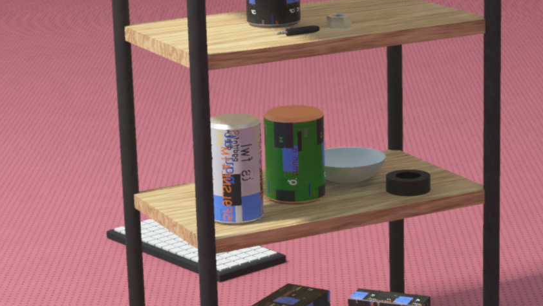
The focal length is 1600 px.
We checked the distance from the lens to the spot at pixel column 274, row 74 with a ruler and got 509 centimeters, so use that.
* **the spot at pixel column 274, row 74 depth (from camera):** 509 centimeters.
